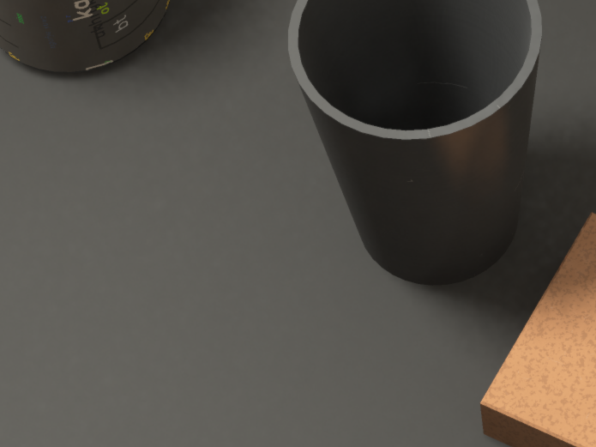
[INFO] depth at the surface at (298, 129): 927 mm
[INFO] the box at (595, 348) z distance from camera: 849 mm
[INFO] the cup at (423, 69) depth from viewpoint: 881 mm
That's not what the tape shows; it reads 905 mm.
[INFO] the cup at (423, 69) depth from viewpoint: 905 mm
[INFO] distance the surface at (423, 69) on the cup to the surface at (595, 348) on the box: 108 mm
